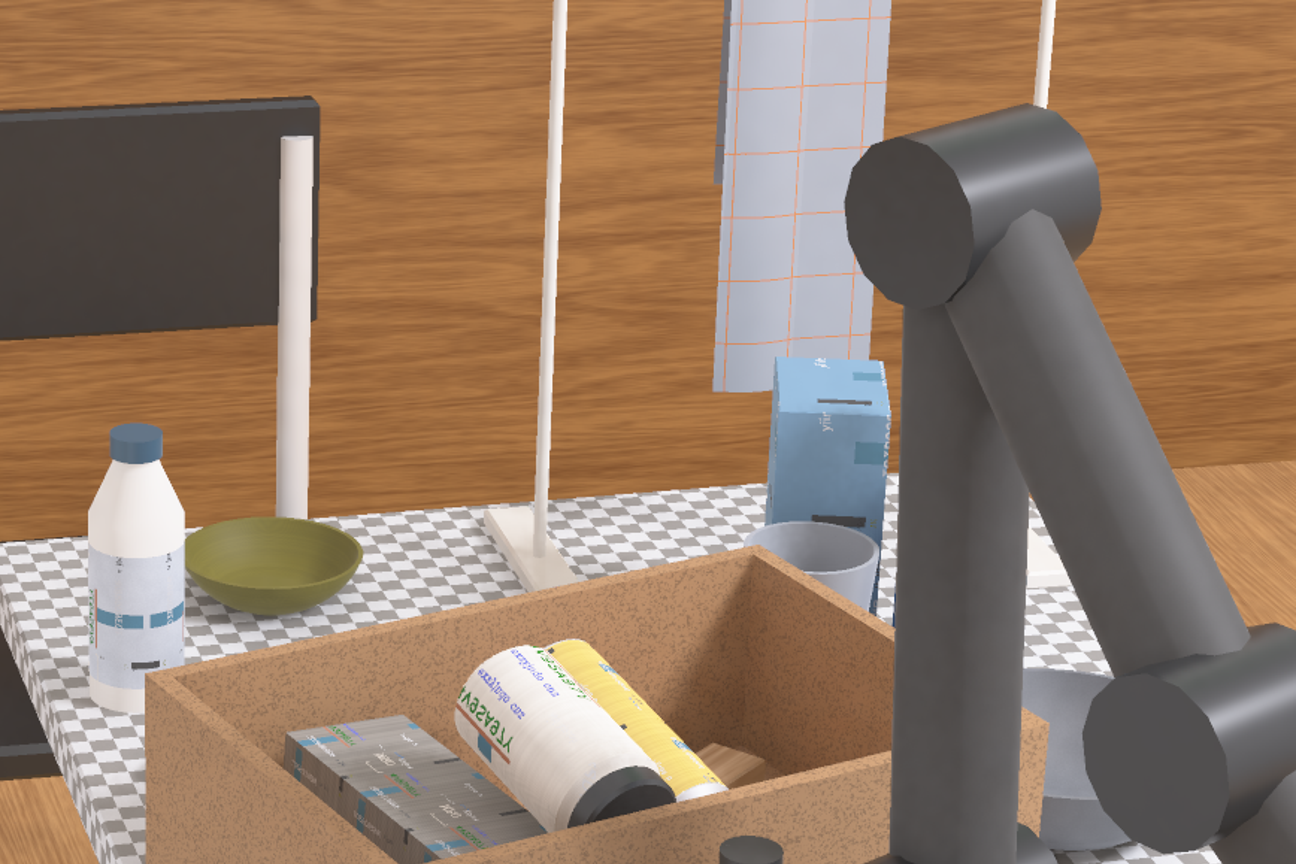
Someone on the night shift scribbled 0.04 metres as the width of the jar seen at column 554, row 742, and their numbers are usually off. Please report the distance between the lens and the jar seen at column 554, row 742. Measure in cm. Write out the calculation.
Physical size ≈ 5.9 cm
Opposite edges: (514, 794), (602, 710)
Apparent size = √((602 - 514)² + (794 - 710)²) = 122 px
Focal length ≈ 4150 px
Depth = focal length × physical size / apparent size = 4150 × 5.9 / 122 = 200.7 cm
